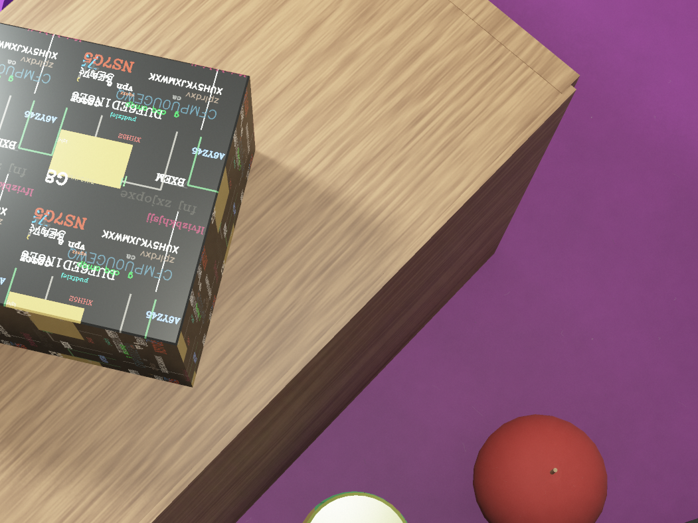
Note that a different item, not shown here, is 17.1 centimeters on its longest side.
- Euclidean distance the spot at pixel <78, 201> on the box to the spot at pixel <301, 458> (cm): 36.2
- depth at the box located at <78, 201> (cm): 50.4
